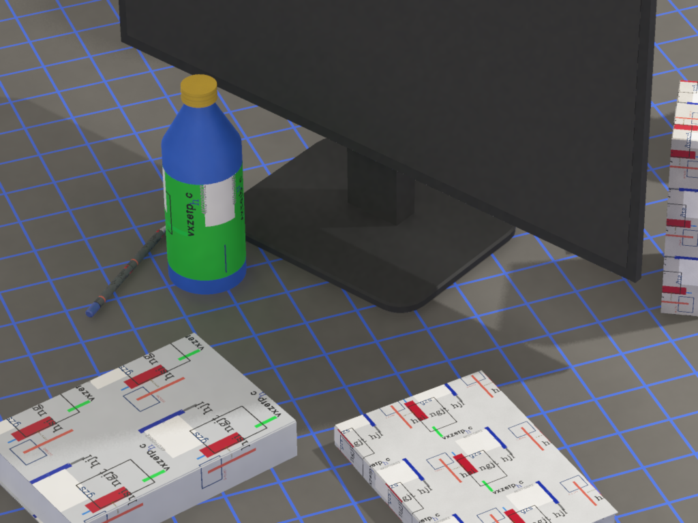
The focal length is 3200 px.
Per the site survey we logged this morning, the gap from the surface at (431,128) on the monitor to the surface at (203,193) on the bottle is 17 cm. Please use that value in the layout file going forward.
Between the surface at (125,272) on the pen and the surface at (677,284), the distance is 40 cm.
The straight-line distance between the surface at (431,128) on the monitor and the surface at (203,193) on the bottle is 17 cm.
